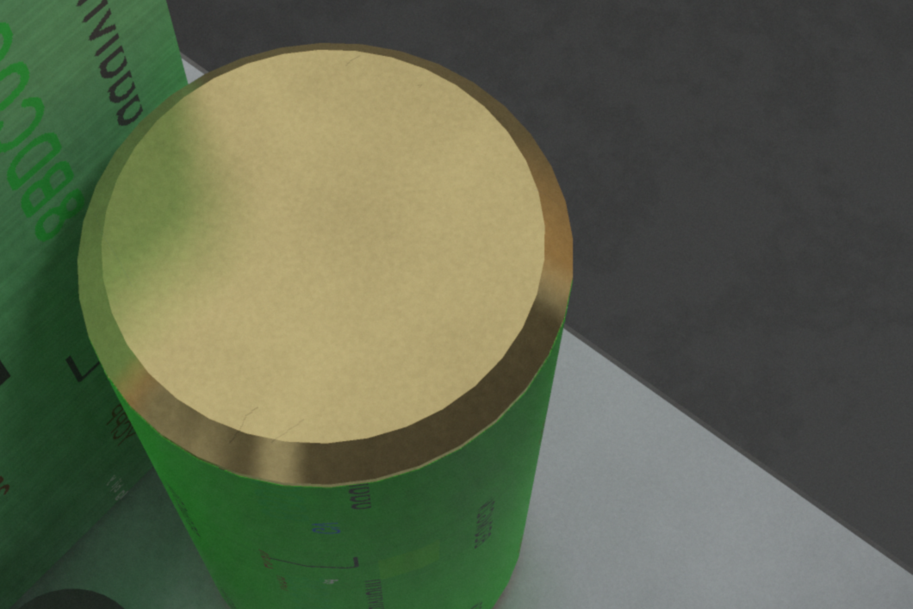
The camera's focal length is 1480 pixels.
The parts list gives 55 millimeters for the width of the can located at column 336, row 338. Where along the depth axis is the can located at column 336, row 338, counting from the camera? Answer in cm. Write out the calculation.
Actual span ≈ 5.5 cm (given)
Endpoints: (147, 454), (571, 233)
Apparent span = √((571 - 147)² + (454 - 233)²) = 478 px
Depth = focal length × actual span / apparent span = 1480 × 5.5 / 478 = 17.0 cm
